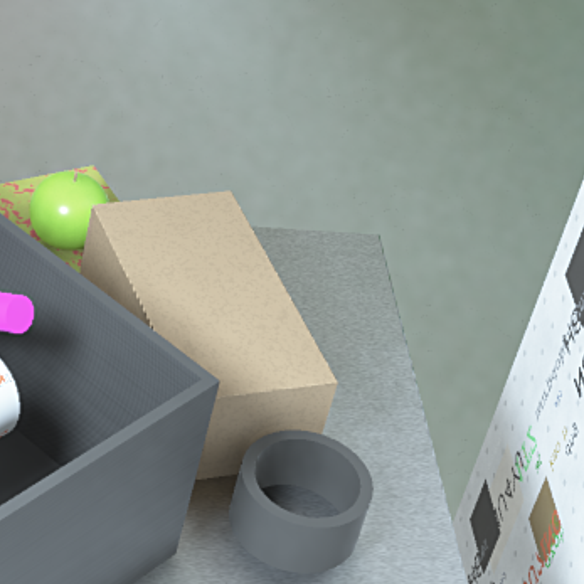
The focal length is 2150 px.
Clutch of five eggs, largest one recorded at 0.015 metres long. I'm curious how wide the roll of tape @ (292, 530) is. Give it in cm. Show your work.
Depth ≈ 149.9 cm
Endpoints: (237, 480), (362, 522)
Size in pixels = √((362 − 237)² + (522 − 480)²) = 132 px
Physical size = depth × size in pixels ÷ focal length = 149.9 × 132 ÷ 2150 = 9.2 cm
